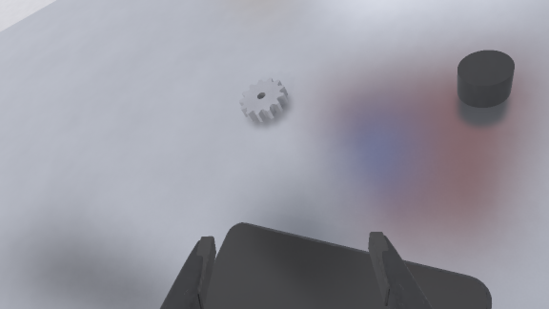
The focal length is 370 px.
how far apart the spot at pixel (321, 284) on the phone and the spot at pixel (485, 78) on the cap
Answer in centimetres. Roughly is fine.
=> 15 centimetres
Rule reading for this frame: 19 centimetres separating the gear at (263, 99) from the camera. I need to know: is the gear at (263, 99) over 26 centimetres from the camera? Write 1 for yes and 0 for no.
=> 0
